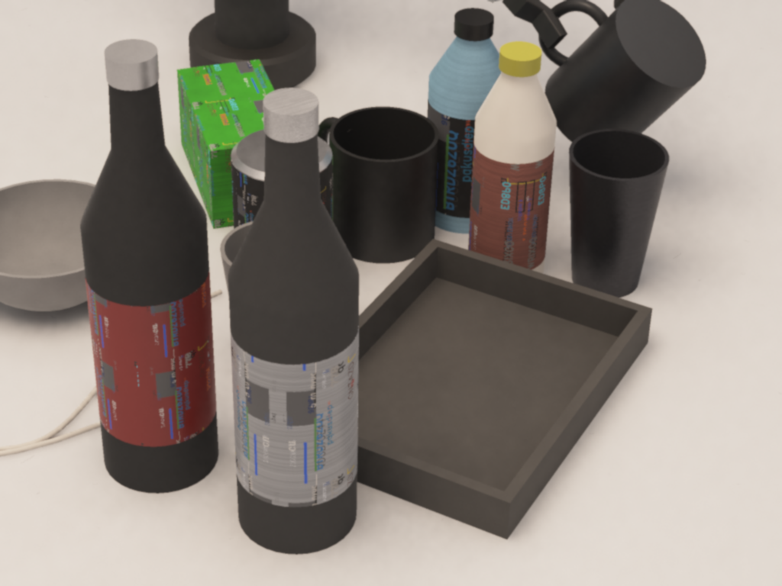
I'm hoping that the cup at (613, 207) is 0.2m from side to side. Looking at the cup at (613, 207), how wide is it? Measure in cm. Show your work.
Distance: about 127.4 cm
Opposite edges: (570, 200), (653, 221)
Span in pixels = sqrt((653 - 570)^2 + (221 - 200)^2) = 86 px
Focal length: about 1730 px
Physical span = distance * span in pixels / focal length = 127.4 * 86 / 1730 = 6.3 cm
